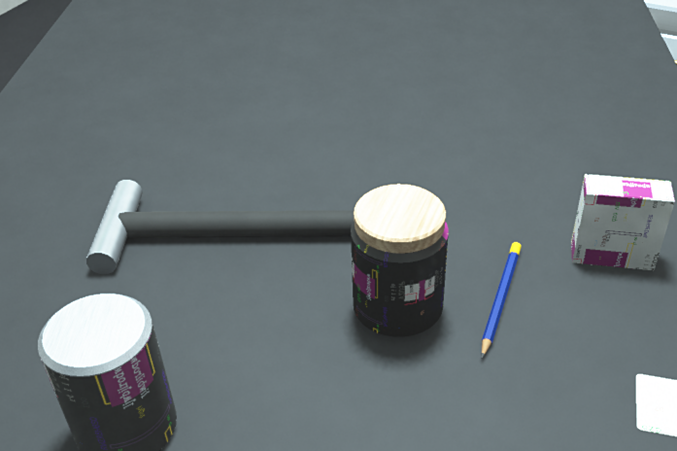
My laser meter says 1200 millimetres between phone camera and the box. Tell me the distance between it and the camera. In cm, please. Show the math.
Distance from the camera = 120.0 cm (from the question)
So the depth is 120.0 cm.
